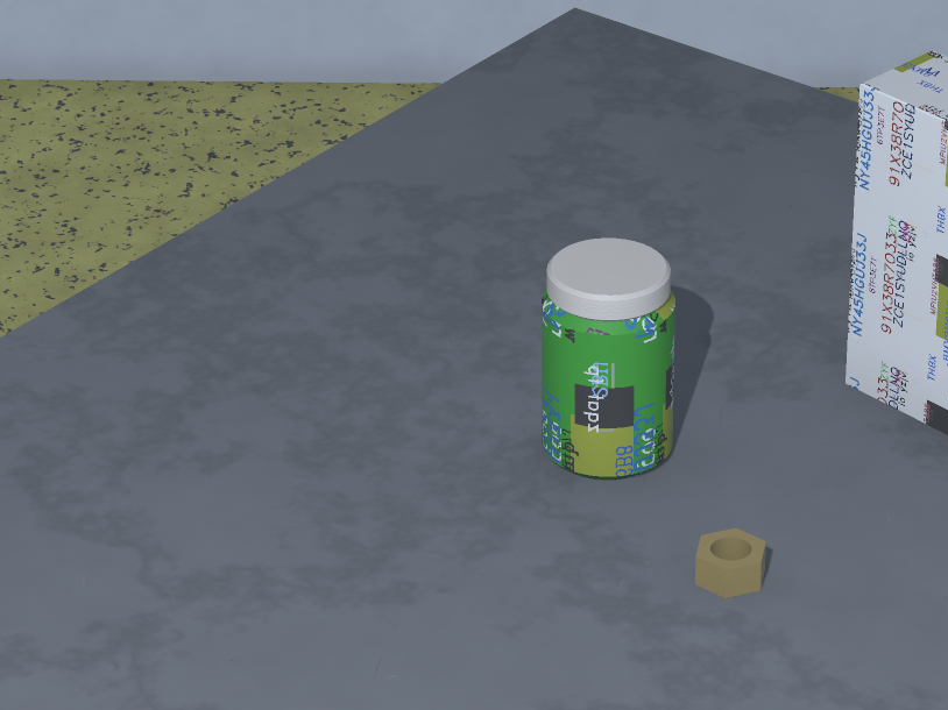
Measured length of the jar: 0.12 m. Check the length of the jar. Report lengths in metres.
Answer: The true length of the jar, not its pixel size, is 0.12 m.
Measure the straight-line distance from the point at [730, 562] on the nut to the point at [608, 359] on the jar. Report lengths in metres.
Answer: A string stretched from the point at [730, 562] on the nut to the point at [608, 359] on the jar would measure 0.12 m.
